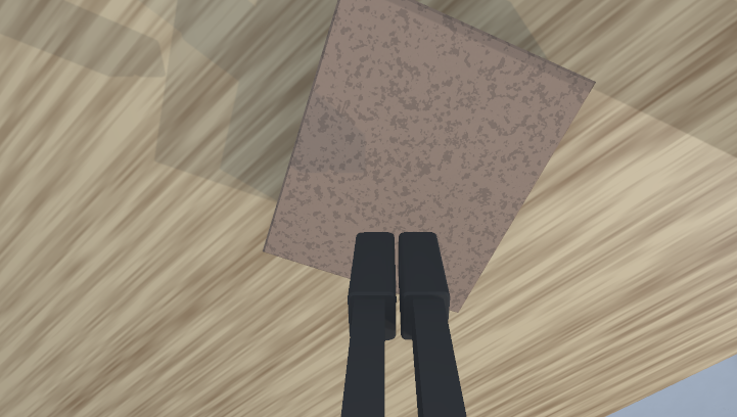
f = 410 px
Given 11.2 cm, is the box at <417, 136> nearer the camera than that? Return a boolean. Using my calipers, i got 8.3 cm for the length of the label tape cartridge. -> False.
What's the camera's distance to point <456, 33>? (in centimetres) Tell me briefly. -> Looks like 11.8 cm.
